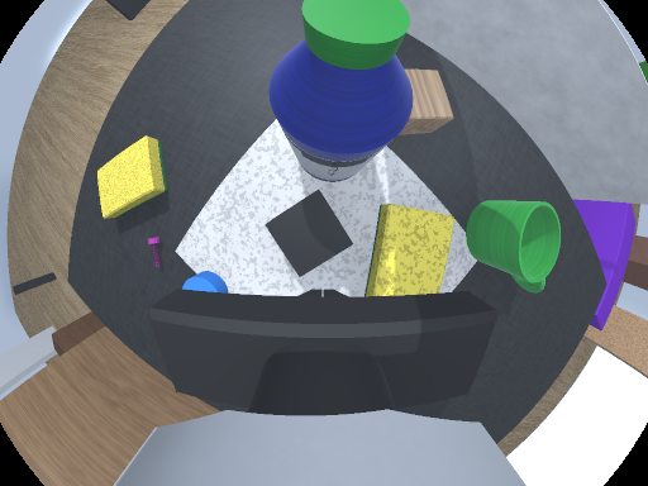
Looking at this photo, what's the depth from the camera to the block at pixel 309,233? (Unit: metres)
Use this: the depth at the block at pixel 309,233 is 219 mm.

0.219

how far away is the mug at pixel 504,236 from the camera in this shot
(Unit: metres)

0.203

